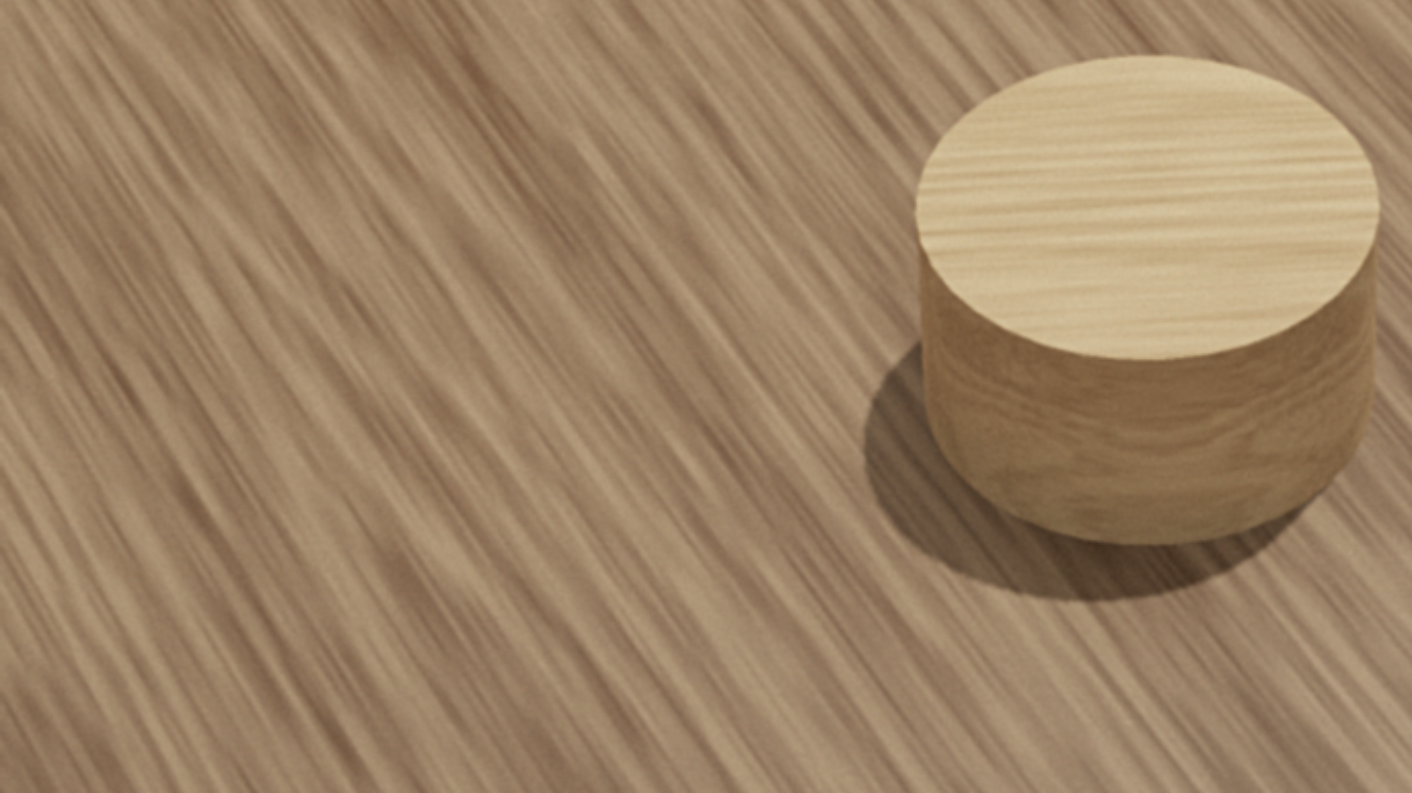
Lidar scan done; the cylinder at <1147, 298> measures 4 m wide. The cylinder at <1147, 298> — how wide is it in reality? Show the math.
4 m can't be right, so I'll go by the picture.
Distance from the camera ≈ 46.1 cm
Endpoints: (921, 299), (1376, 299)
Size in pixels = 1376 − 921 = 455 px
Focal length ≈ 5550 px
Real size = distance from the camera × size in pixels / focal length = 46.1 × 455 / 5550 = 3.8 cm
